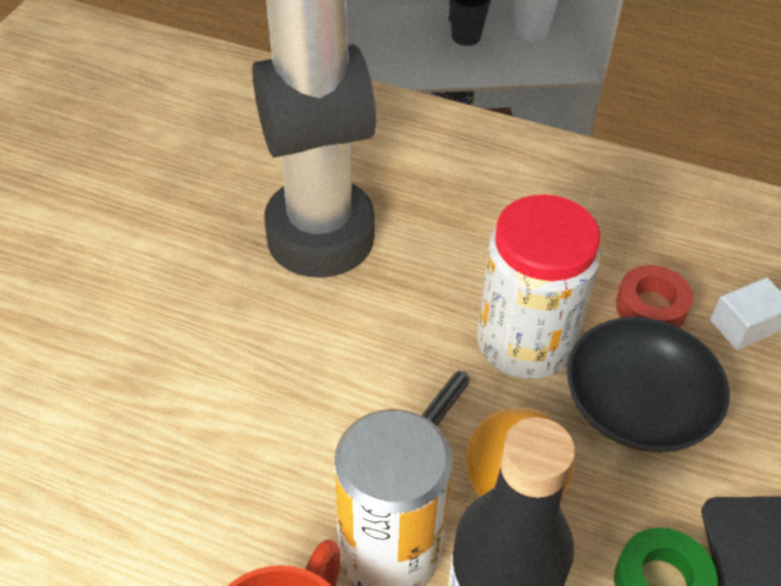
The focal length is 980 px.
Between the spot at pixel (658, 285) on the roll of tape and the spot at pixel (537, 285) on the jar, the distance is 175 mm.
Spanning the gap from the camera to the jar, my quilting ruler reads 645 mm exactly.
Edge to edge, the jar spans 72 mm.
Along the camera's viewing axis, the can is 529 mm out.
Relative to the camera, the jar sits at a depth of 645 mm.
